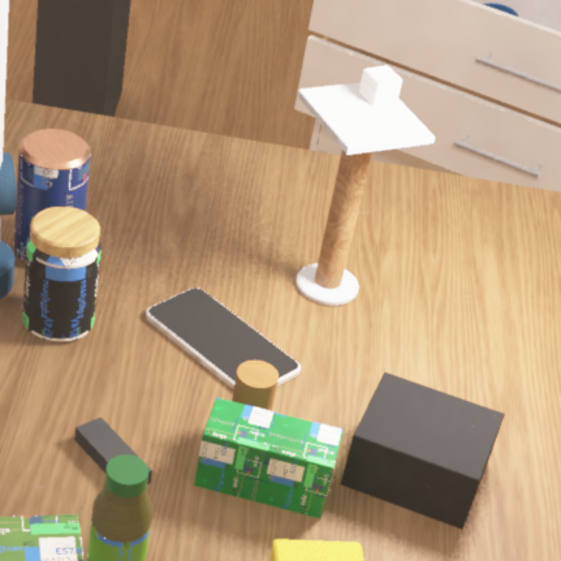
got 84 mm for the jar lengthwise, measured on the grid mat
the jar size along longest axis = 84 mm
